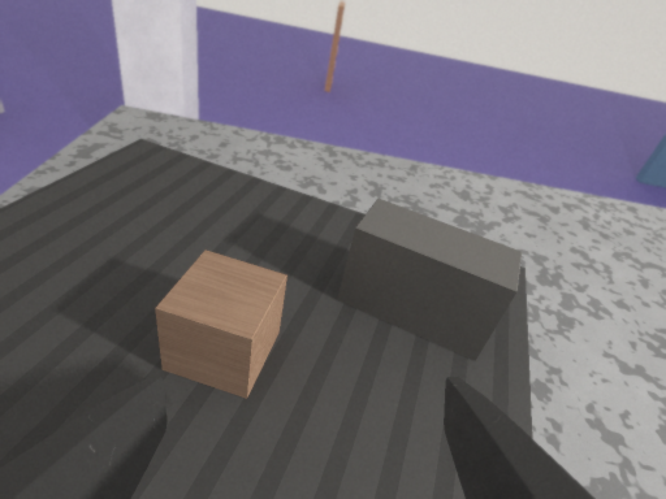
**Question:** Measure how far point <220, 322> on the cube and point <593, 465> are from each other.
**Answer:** 17.9 centimetres.

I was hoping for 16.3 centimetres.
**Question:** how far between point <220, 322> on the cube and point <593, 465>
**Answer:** 17.9 centimetres.

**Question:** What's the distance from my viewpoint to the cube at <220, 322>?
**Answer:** 16.9 centimetres.

